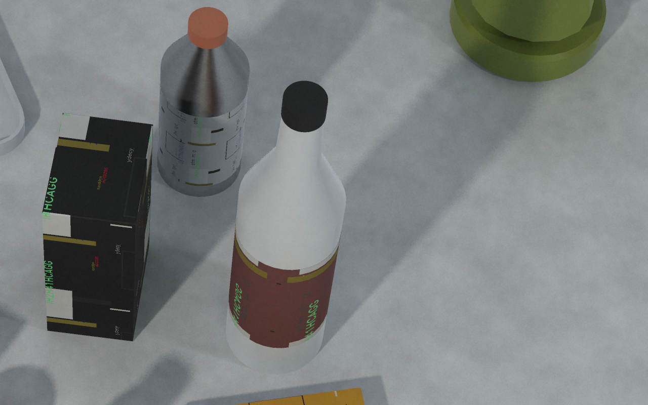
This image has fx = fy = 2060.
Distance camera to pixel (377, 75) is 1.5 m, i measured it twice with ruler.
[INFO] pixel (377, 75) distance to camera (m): 1.5
